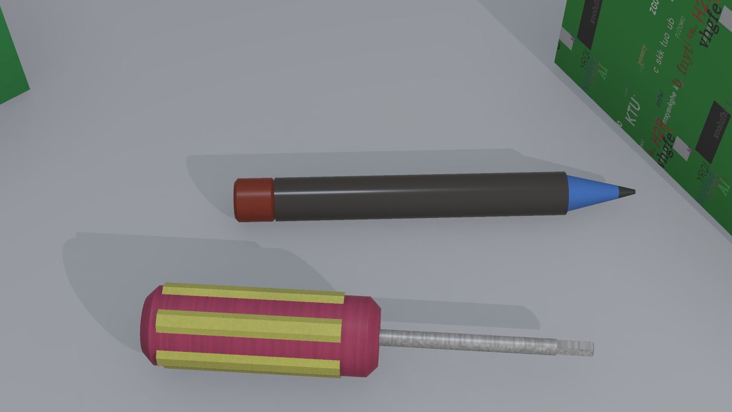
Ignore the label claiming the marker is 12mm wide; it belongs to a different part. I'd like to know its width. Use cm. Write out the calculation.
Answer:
Distance ~ 33.9 cm
Opposite edges: (434, 174), (434, 217)
Span in the image = 217 - 174 = 43 px
Focal length ~ 1130 px
True span = distance * span in the image / focal length = 33.9 * 43 / 1130 = 1.3 cm
